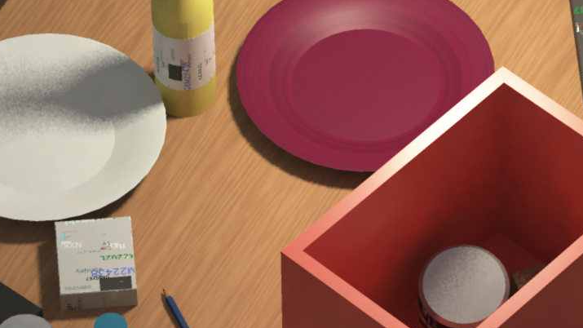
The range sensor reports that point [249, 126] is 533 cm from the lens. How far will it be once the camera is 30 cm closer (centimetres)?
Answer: 503 cm
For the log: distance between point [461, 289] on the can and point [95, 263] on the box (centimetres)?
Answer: 45 cm
